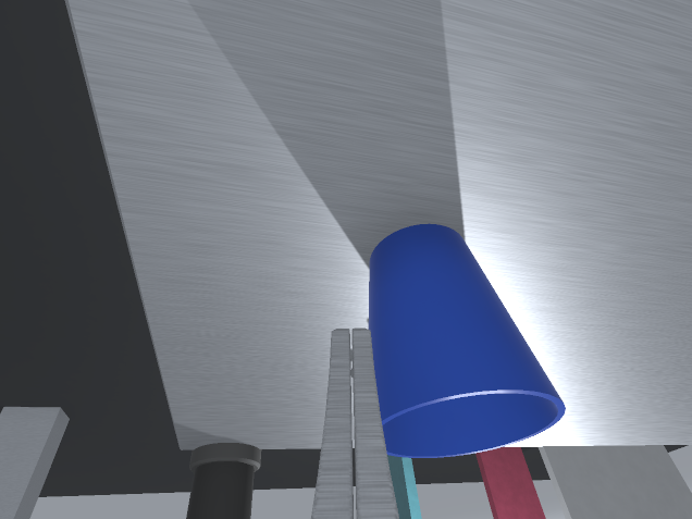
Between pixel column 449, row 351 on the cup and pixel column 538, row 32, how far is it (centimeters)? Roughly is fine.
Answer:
13
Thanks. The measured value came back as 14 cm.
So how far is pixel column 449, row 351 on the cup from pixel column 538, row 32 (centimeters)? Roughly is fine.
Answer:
14
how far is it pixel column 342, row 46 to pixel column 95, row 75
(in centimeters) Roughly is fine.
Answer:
10
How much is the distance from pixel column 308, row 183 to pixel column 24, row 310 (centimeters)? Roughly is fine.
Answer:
196
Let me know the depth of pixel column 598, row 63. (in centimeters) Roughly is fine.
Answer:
17
